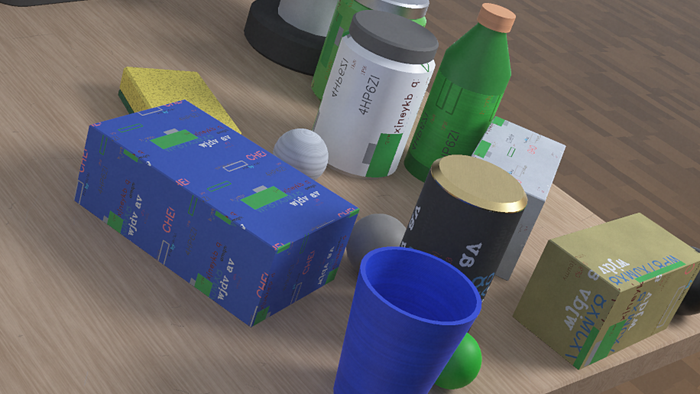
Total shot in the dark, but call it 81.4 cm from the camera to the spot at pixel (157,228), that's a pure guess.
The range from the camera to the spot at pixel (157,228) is 68.8 cm.
